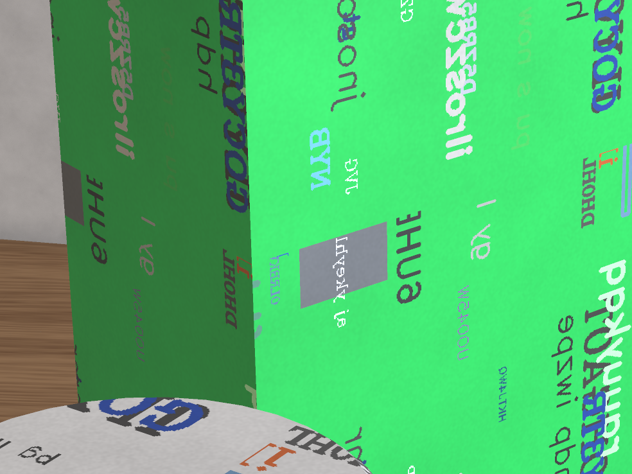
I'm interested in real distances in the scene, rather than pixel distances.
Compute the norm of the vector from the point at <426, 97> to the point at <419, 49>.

0.9 centimeters

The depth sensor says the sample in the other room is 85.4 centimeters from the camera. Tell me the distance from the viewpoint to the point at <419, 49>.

37.6 centimeters

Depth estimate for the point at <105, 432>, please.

31.8 centimeters

